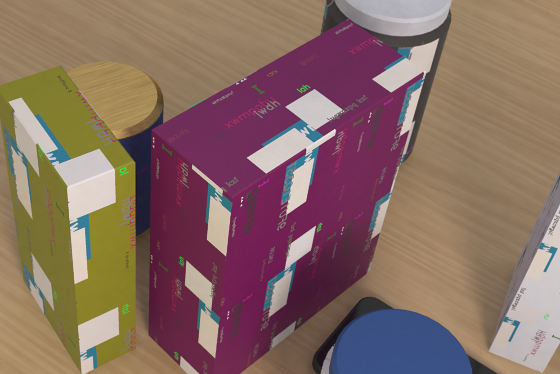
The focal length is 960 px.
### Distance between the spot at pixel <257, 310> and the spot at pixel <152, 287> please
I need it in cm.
6.7 cm.

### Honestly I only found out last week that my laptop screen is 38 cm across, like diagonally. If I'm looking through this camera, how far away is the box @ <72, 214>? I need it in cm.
49.3 cm.

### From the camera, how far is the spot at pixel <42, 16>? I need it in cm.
83.8 cm.

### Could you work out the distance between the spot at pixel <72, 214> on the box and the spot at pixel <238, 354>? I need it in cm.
15.8 cm.

